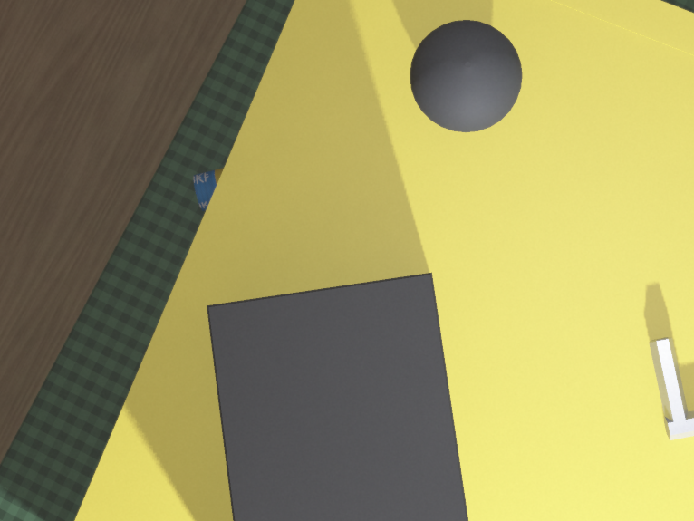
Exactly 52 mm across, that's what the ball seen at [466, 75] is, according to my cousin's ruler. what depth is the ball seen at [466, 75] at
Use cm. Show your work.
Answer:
Real size: about 5.2 cm (your figure)
Edge pixels: (426, 115), (505, 36)
Size in pixels = sqrt((505 - 426)^2 + (115 - 36)^2) = 112 px
Focal length: about 1330 px
Distance from the camera = focal length * real size / size in pixels = 1330 * 5.2 / 112 = 61.8 cm
